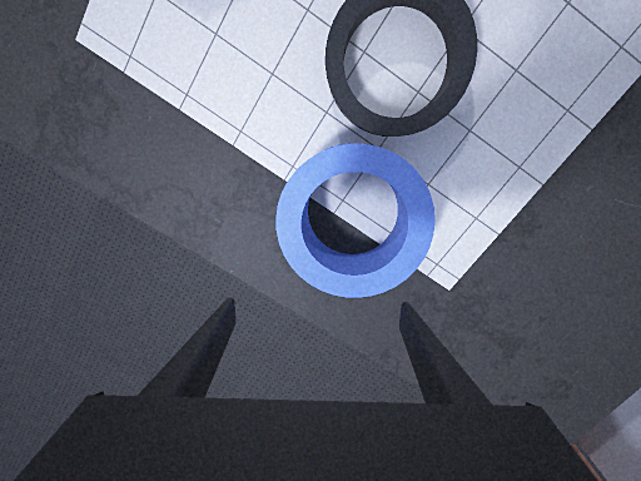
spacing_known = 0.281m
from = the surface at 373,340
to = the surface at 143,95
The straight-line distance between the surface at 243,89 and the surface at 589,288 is 0.324m.
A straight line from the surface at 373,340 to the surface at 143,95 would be 0.281m long.
